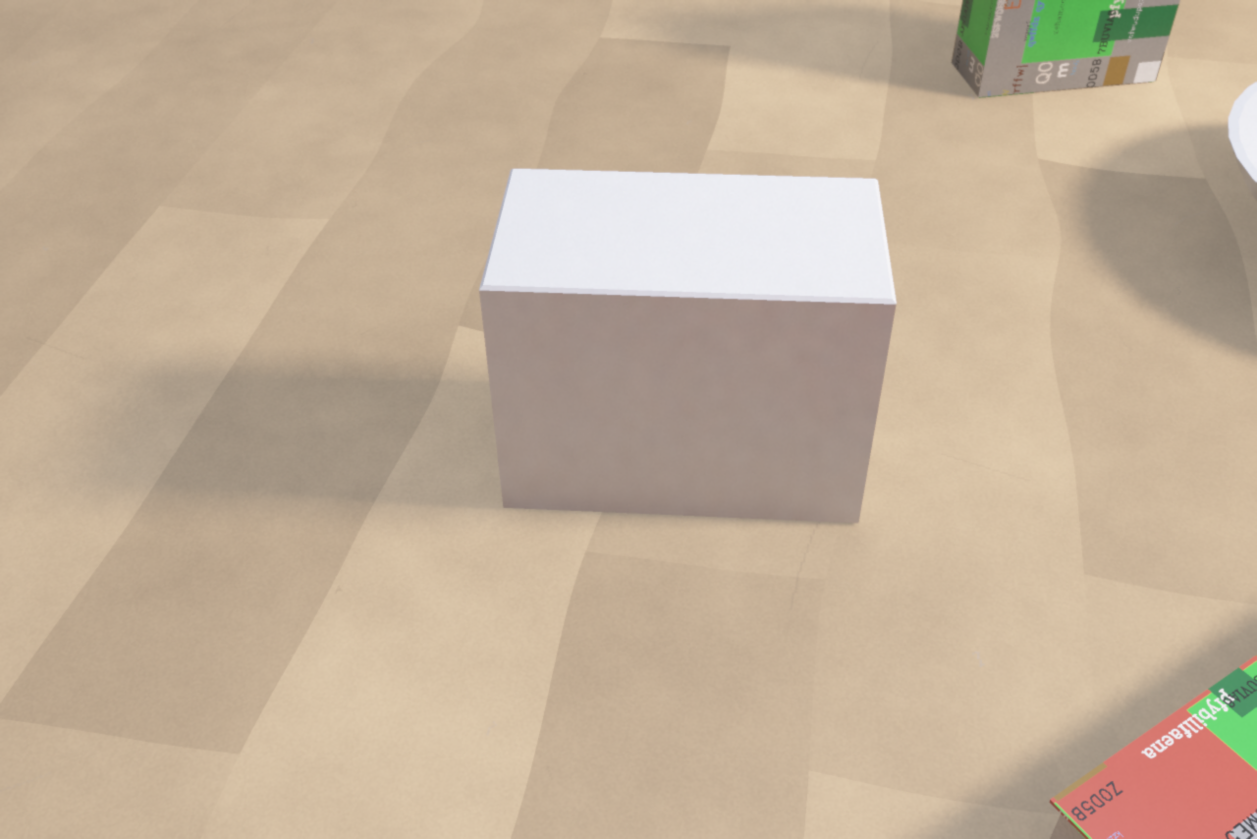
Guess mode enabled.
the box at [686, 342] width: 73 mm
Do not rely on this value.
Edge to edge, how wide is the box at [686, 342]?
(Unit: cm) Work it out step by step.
Distance ≈ 26.2 cm
Opposite edges: (484, 334), (886, 352)
Apparent span = √((886 - 484)² + (352 - 334)²) = 402 px
Focal length ≈ 1240 px
Real span = distance · apparent span / focal length = 26.2 · 402 / 1240 = 8.5 cm
